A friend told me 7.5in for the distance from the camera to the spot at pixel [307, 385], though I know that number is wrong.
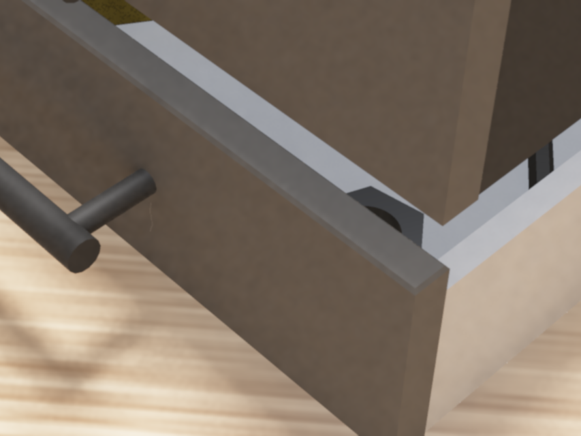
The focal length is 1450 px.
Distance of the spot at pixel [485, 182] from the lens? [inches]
12.9in
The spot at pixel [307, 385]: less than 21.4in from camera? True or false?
True
